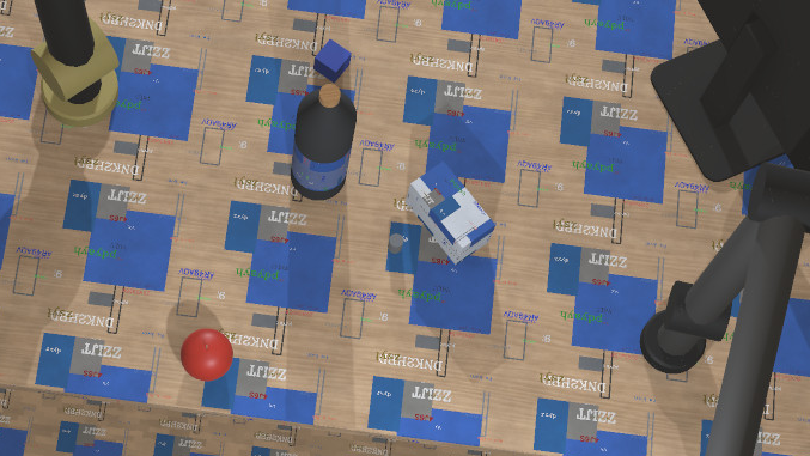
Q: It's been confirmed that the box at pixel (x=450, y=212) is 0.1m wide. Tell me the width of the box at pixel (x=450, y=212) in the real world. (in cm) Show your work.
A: Physical size ≈ 10.0 cm (from the question)
There's nothing to calculate: the width is 10.0 cm.
